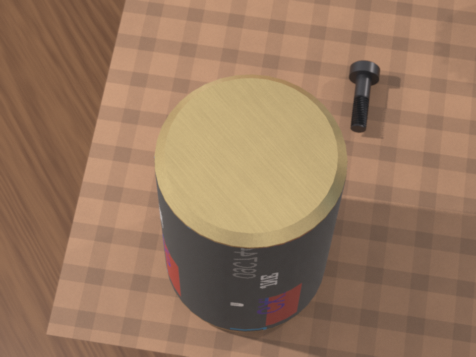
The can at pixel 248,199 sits 43 centimetres from the camera.
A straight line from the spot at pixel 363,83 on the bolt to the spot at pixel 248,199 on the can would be 15.7 centimetres long.
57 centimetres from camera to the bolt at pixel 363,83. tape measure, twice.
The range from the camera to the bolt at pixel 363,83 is 57 centimetres.
